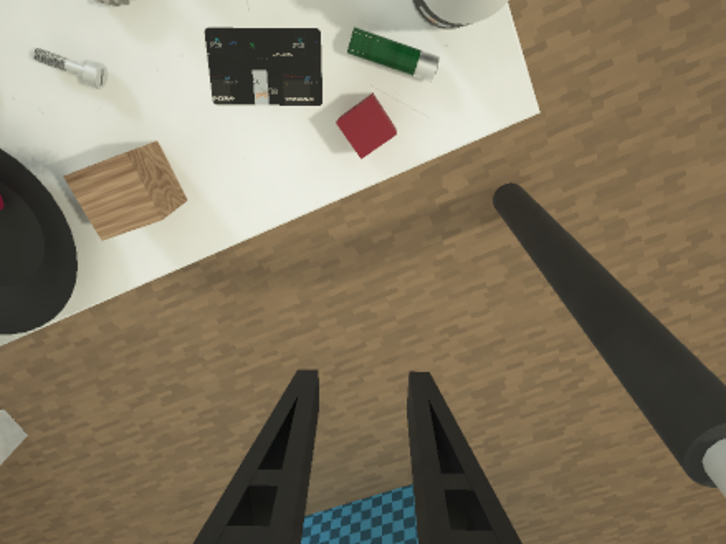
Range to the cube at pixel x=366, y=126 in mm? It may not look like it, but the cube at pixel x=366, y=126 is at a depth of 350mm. 350mm.
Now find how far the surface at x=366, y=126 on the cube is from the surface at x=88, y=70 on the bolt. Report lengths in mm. 206mm.
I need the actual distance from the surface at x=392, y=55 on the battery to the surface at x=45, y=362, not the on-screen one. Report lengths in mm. 1725mm.
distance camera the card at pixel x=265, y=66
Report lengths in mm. 365mm.
